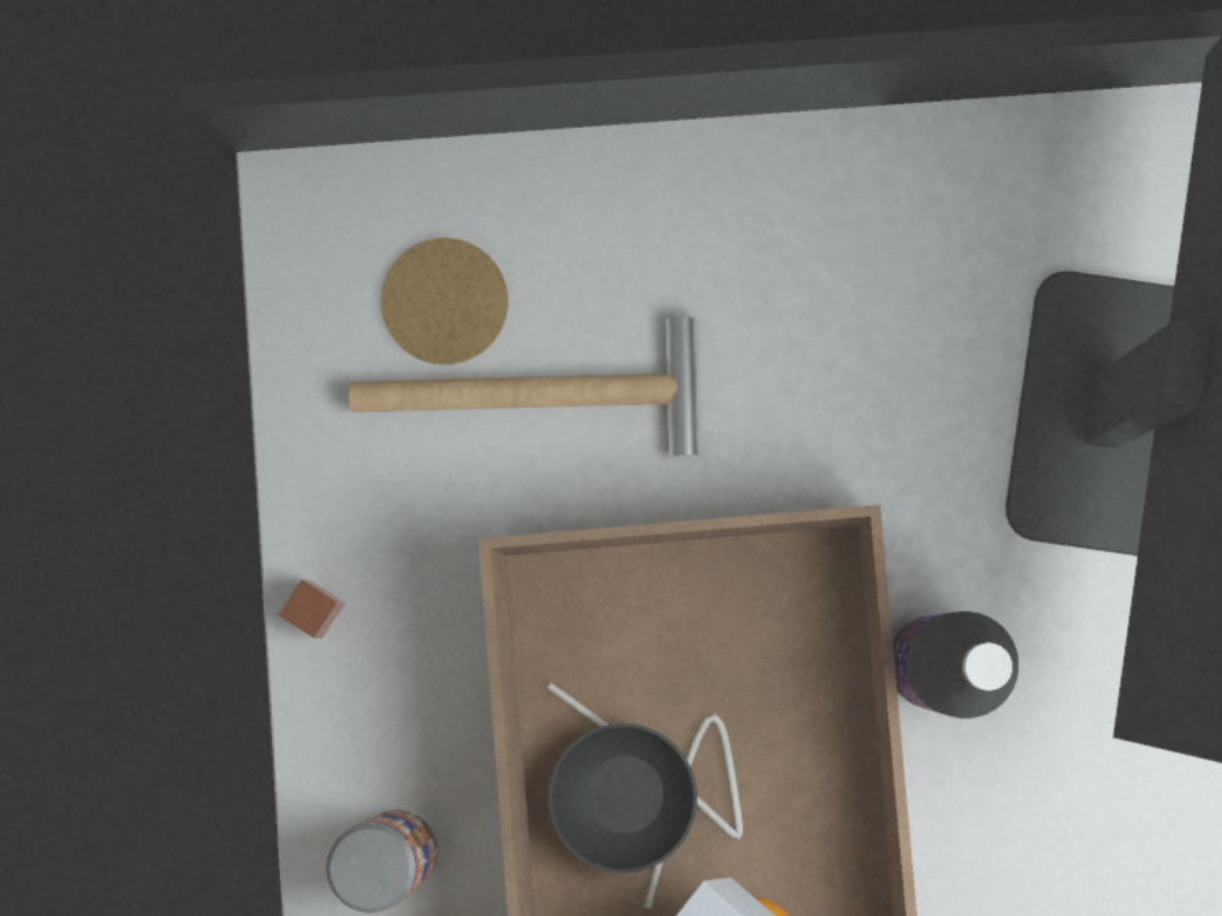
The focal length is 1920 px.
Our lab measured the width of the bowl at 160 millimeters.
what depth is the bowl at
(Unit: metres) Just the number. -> 2.1
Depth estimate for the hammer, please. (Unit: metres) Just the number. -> 2.1
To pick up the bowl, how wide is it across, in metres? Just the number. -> 0.16
